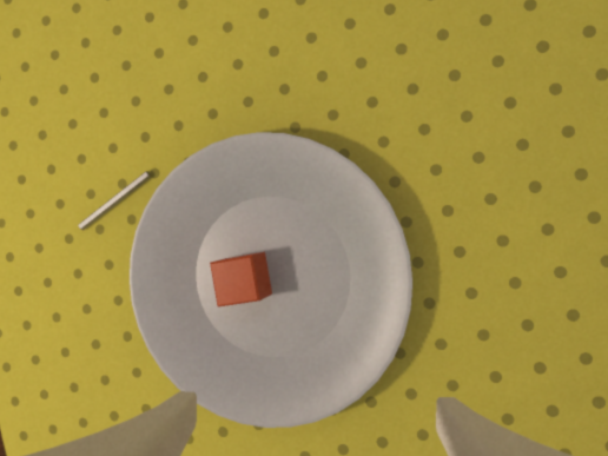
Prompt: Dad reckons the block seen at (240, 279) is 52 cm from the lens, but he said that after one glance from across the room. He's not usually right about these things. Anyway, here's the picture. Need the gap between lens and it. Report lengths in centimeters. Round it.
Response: 39

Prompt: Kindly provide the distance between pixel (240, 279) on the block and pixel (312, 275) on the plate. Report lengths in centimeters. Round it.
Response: 6

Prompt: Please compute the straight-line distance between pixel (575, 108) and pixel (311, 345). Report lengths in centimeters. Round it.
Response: 25

